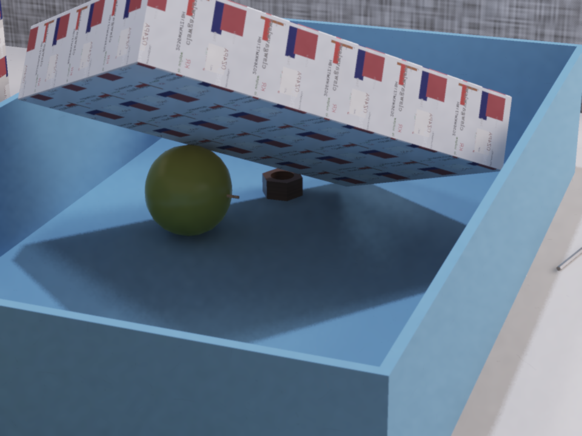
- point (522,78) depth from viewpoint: 1.15m
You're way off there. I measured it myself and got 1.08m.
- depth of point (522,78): 1.08m
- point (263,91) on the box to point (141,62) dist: 0.08m
